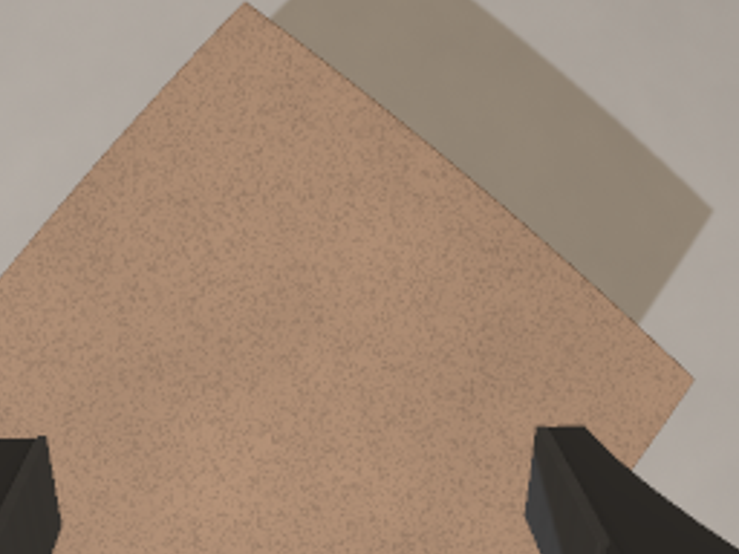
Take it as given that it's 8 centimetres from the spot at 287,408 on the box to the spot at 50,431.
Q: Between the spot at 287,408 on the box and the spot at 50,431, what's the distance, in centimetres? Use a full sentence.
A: The straight-line distance between the spot at 287,408 on the box and the spot at 50,431 is 8 centimetres.
